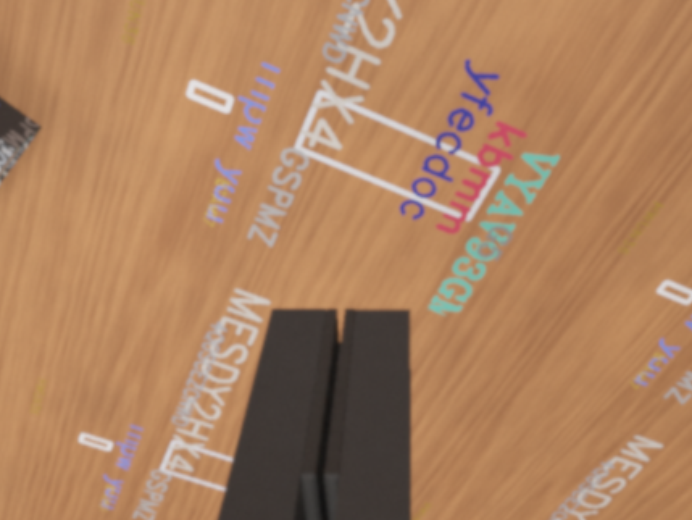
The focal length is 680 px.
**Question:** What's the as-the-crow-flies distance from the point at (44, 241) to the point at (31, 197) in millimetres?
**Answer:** 26 mm

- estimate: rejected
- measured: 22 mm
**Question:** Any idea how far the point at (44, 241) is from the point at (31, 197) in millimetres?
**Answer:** 22 mm

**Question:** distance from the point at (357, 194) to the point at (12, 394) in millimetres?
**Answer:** 217 mm

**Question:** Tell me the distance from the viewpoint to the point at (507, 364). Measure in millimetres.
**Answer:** 328 mm

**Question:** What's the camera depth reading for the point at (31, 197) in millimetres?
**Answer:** 297 mm

